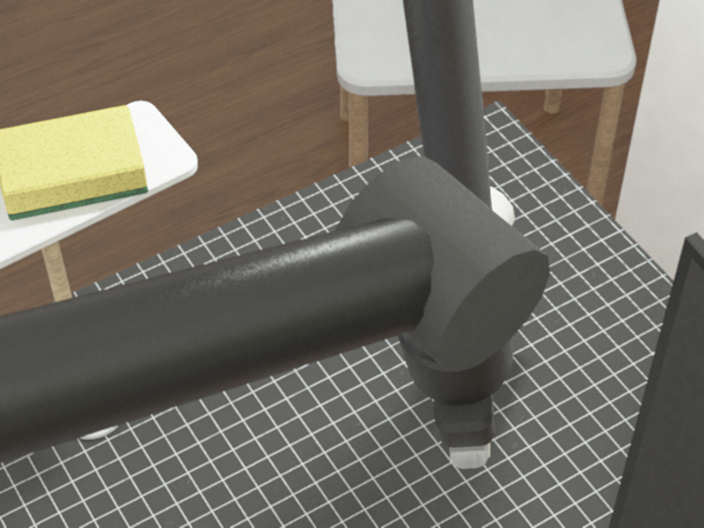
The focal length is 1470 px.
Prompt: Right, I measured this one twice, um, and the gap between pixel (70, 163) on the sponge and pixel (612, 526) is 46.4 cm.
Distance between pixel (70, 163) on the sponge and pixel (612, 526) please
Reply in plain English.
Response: As the crow flies, pixel (70, 163) on the sponge to pixel (612, 526) is 46.4 cm.

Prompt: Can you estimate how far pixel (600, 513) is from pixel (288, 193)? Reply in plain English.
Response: The 3D distance between pixel (288, 193) and pixel (600, 513) comes to 155 cm.

